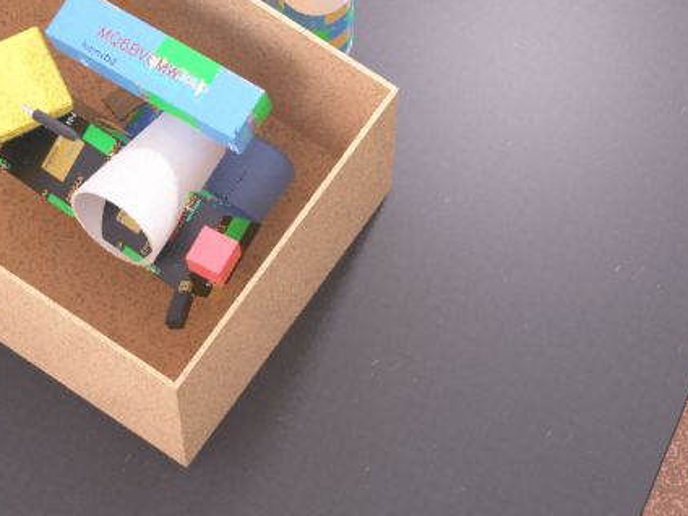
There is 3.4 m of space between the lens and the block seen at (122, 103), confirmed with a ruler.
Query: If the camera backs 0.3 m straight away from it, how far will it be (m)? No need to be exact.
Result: That comes to 3.7 m.
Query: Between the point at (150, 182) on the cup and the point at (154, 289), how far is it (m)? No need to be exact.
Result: Straight line: 0.2 m.
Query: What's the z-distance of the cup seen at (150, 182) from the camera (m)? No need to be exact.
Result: 3.2 m from the camera.
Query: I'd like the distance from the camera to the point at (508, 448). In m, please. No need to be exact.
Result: The camera is 3.4 m from the point at (508, 448).
